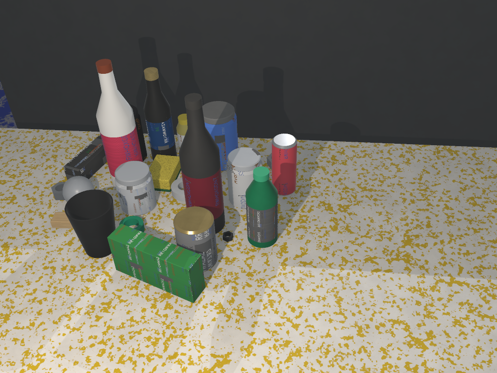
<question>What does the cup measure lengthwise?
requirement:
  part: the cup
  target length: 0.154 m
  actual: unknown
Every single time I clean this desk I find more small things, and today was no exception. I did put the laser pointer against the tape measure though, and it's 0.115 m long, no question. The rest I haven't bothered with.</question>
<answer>0.114 m</answer>
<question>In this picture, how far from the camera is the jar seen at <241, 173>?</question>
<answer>1.105 m</answer>
